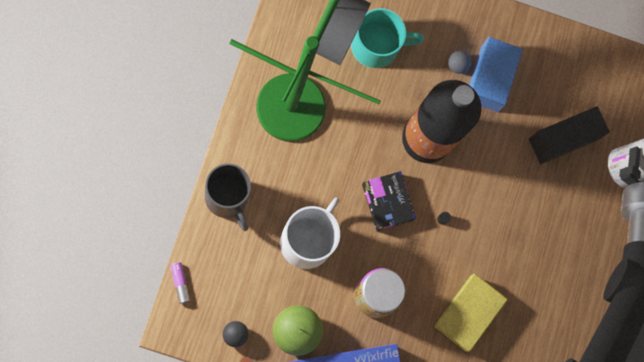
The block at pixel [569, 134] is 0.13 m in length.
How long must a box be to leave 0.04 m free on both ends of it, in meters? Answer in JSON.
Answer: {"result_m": 0.21}
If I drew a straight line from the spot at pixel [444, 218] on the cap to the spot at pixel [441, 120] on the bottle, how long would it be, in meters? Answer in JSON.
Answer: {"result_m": 0.26}
